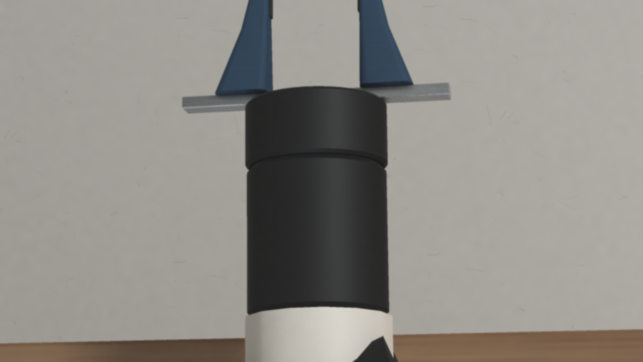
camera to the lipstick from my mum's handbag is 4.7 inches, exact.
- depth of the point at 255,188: 35 inches
